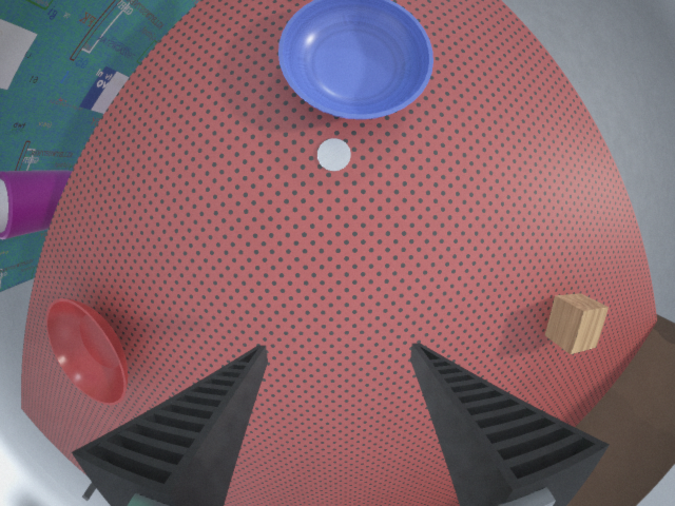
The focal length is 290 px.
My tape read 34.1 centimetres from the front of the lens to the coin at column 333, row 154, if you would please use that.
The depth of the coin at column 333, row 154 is 34.1 centimetres.
